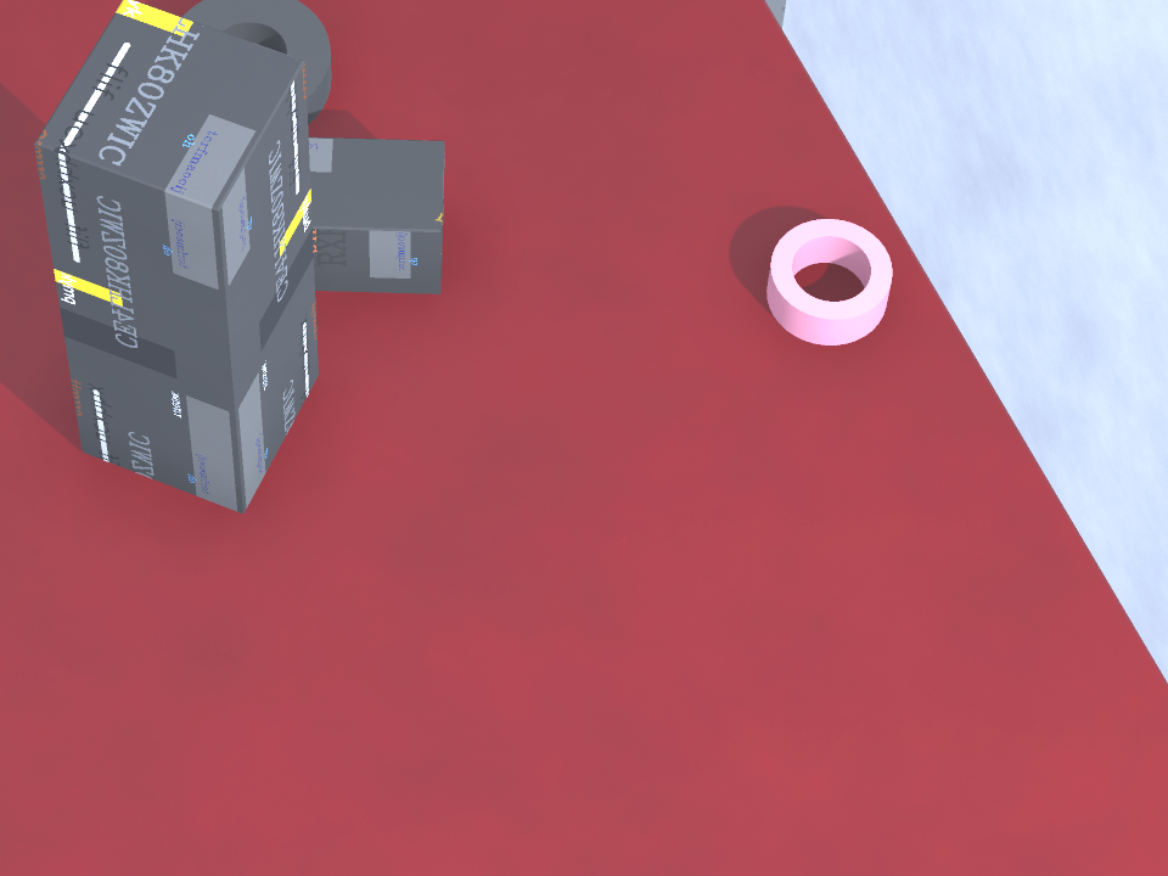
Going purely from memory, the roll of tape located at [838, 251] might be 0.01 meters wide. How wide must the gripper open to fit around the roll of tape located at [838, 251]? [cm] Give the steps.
Distance ≈ 139.4 cm
Edge pixels: (769, 272), (888, 292)
Size in the image = √((888 - 769)² + (292 - 272)²) = 121 px
Focal length ≈ 3460 px
Real size = distance × size in the image / focal length = 139.4 × 121 / 3460 = 4.9 cm
